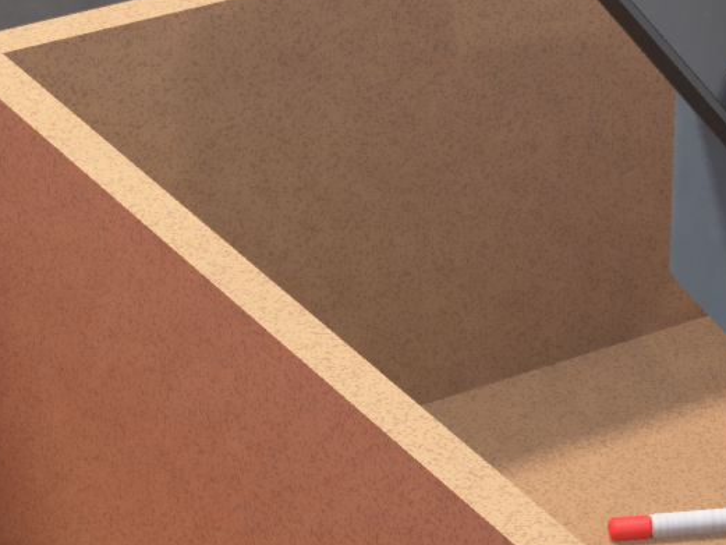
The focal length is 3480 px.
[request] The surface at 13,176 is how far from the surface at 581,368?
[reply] about 267 mm
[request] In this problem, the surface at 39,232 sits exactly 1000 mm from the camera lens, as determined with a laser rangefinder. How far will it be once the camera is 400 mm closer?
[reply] 600 mm
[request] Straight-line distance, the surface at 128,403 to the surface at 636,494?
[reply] about 221 mm
